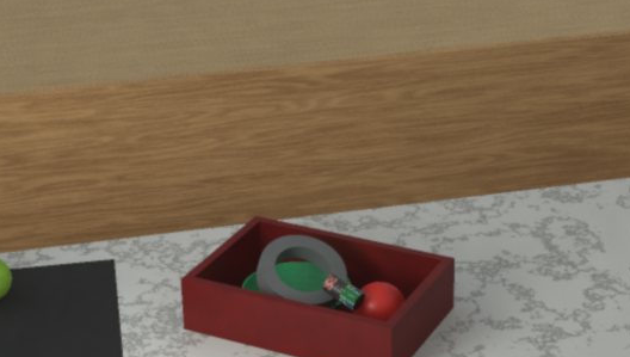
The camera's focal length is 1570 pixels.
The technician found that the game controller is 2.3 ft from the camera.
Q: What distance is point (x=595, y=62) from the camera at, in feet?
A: 8.8 ft.
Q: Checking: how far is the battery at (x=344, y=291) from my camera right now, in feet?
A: 6.5 ft.
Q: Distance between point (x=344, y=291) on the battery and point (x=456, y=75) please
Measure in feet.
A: 2.4 ft.
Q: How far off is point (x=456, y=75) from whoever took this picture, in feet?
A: 8.7 ft.
